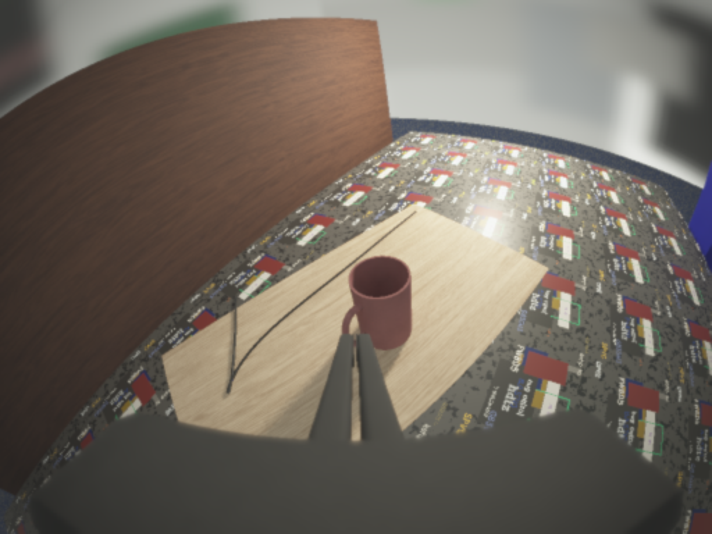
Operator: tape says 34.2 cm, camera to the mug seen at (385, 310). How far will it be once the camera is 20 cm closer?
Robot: Going by the figure you gave, it's 14.2 cm.
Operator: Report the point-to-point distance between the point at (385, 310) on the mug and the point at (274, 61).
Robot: 75 cm
